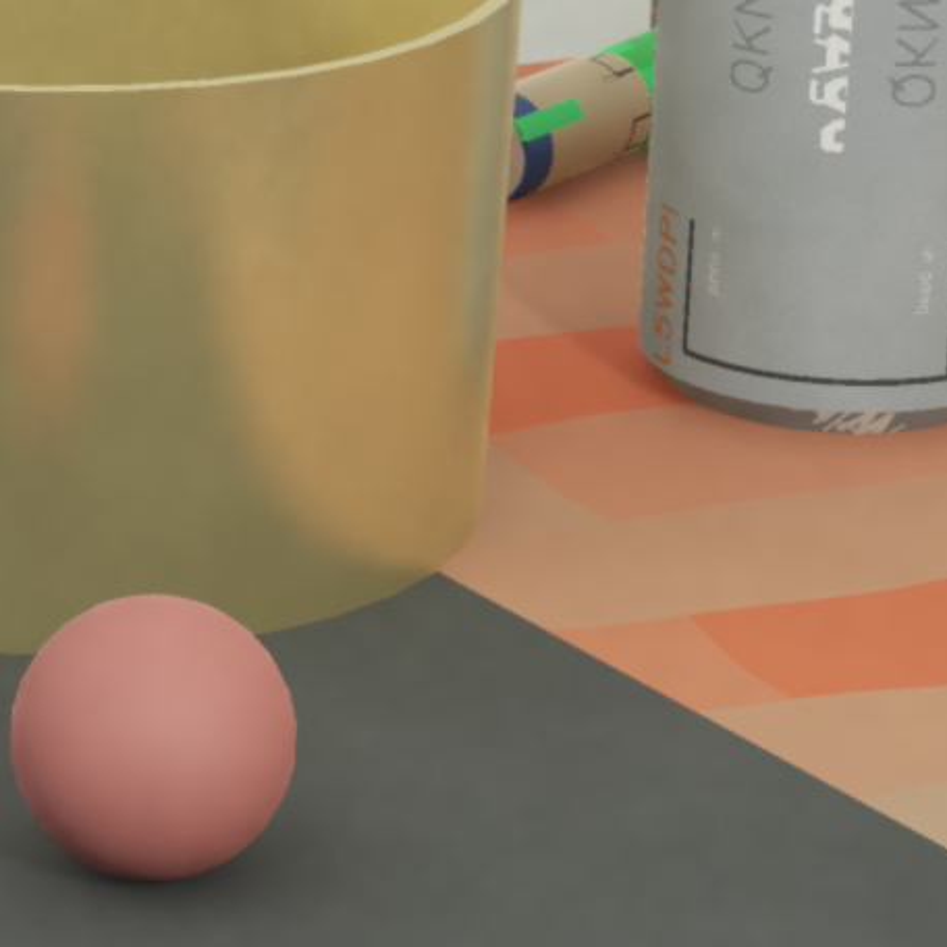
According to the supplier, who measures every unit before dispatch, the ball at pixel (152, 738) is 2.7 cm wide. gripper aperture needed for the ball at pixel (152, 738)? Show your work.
Physical size = 2.7 cm (as stated)
There's nothing to calculate: the width is 2.7 cm.
